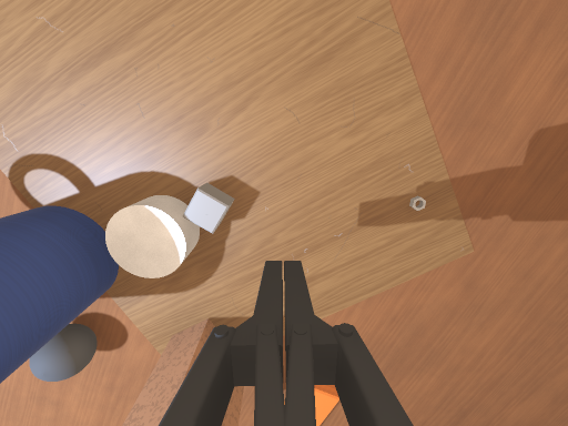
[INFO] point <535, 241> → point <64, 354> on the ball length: 0.394 meters.
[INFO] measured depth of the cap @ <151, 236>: 0.169 meters.
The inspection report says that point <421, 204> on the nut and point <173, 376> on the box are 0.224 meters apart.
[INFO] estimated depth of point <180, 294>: 0.218 meters.
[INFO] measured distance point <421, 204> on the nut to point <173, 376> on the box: 0.224 meters.
